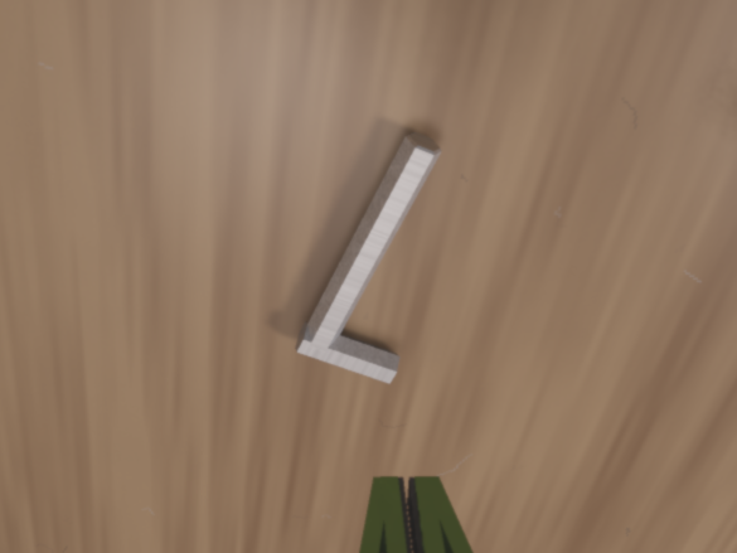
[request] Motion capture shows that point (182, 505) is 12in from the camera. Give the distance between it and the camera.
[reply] Based on your figure, 12in.
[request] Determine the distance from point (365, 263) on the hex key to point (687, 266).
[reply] I get 3.7in.
